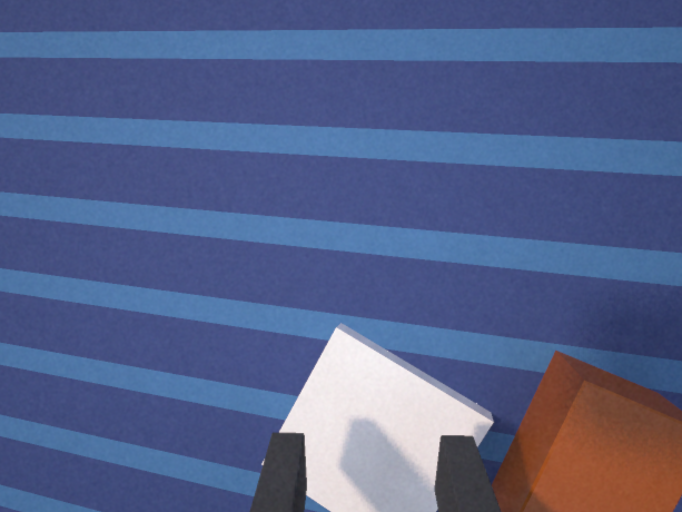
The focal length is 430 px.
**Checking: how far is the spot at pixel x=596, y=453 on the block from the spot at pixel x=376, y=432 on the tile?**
6.6 cm

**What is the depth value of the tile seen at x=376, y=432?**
14.7 cm

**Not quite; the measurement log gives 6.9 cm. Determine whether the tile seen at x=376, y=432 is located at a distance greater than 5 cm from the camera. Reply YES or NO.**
YES

